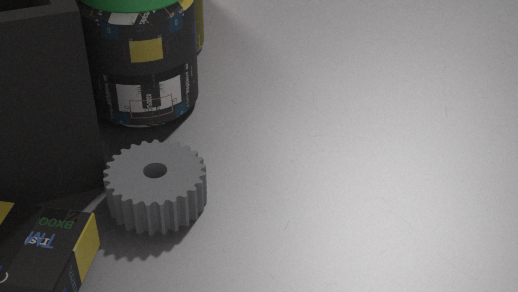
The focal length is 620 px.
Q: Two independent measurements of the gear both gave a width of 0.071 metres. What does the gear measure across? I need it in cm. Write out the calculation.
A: Actual size: about 7.1 cm (given)
Answer: 7.1 cm
